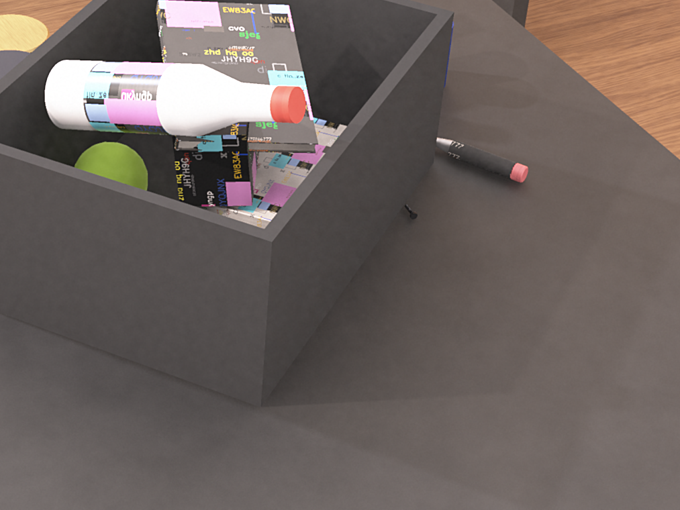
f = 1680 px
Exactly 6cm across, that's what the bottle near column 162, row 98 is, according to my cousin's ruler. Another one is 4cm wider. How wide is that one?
10cm
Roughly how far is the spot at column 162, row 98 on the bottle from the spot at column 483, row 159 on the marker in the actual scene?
41cm
